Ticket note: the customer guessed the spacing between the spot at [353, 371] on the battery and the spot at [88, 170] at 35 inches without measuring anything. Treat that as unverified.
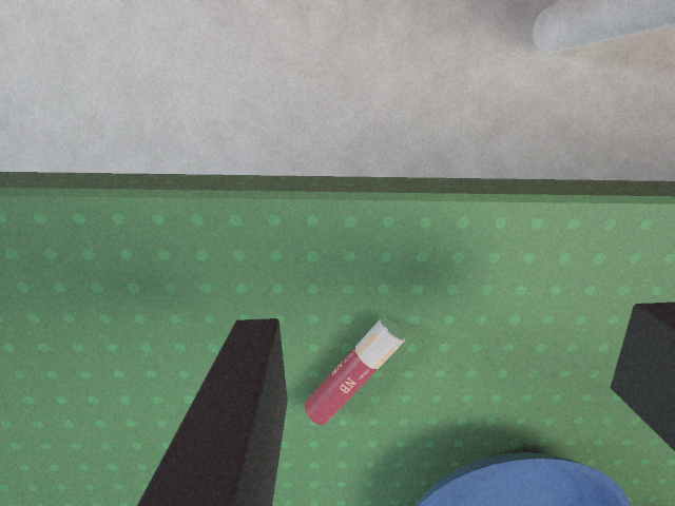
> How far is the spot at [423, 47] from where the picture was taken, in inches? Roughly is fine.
About 31 inches.
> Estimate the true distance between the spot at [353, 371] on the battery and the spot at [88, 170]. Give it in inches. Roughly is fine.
About 39 inches.
